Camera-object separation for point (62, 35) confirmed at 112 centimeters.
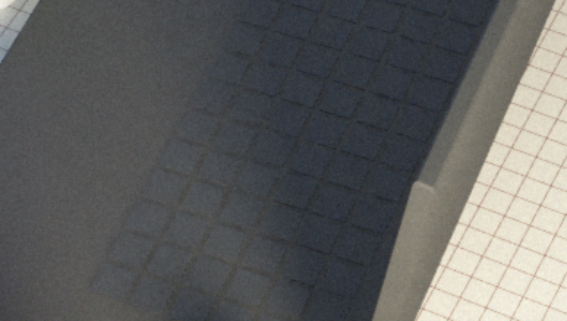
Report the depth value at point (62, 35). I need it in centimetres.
The camera is 112 centimeters from point (62, 35).
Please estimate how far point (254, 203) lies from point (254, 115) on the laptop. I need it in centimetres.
Straight line: 5.1 centimeters.
